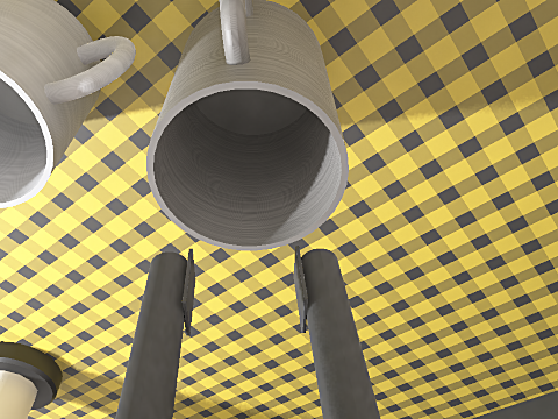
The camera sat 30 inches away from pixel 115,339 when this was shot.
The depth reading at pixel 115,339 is 30 inches.
